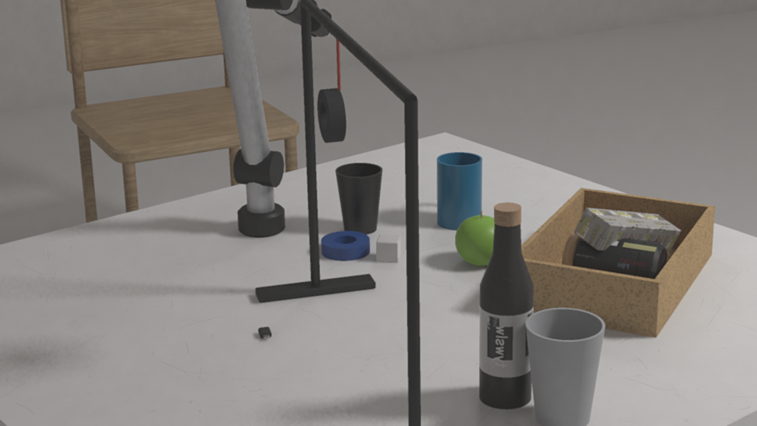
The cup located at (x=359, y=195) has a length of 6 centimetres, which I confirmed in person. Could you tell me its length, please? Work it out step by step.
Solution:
Actual span ≈ 6.0 cm (your figure)
There's nothing to calculate: the length is 6.0 cm.
